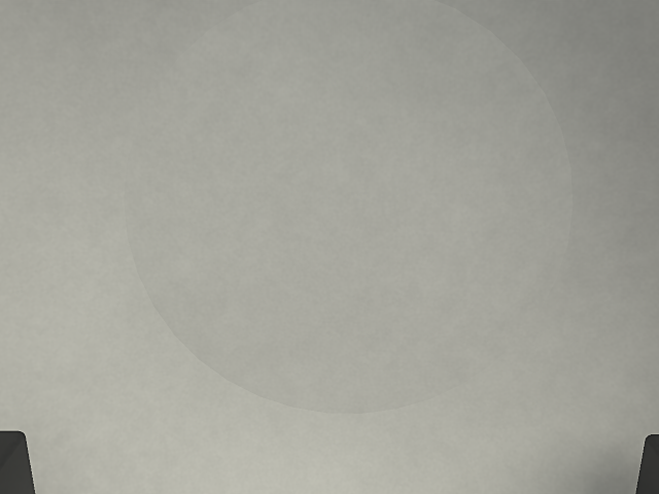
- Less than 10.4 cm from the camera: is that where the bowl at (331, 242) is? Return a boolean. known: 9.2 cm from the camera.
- true
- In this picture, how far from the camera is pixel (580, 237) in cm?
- 9.1 cm.
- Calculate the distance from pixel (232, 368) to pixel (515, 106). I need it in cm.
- It comes to 5.3 cm.
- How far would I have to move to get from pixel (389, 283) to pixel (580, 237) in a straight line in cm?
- Straight line: 2.6 cm.
